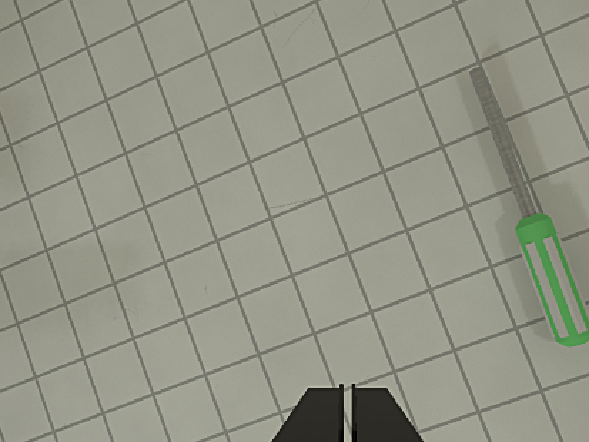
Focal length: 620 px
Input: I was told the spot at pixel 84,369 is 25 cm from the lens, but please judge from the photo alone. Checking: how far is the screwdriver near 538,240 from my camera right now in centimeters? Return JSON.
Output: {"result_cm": 23}
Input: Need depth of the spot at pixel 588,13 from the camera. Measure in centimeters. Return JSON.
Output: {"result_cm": 24.1}
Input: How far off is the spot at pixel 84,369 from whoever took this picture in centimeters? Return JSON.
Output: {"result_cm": 29.9}
